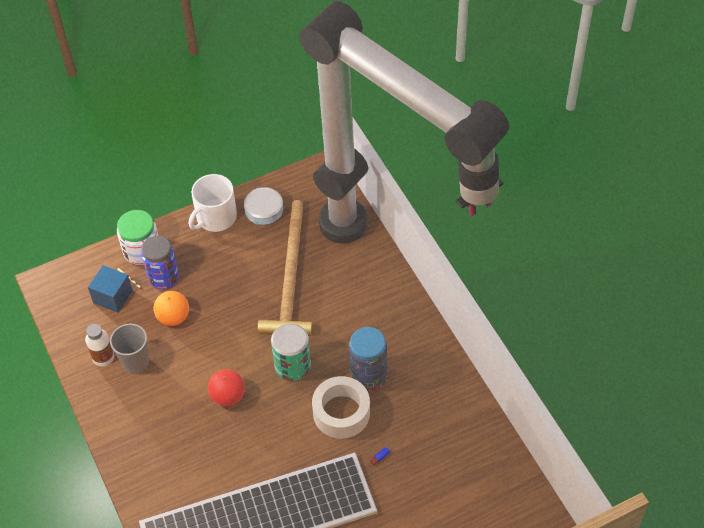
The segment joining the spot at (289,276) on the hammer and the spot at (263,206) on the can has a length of 19 cm.
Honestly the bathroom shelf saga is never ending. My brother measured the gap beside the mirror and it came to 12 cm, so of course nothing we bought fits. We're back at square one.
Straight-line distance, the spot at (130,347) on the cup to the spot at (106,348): 6 cm.
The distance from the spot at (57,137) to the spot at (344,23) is 177 cm.
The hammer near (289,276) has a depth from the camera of 278 cm.
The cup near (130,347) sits 269 cm from the camera.
